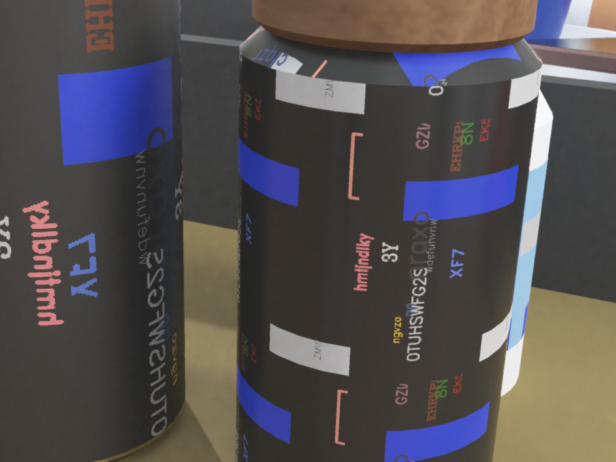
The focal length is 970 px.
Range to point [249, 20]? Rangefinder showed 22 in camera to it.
22 in

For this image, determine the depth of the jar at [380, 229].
around 7.4 in

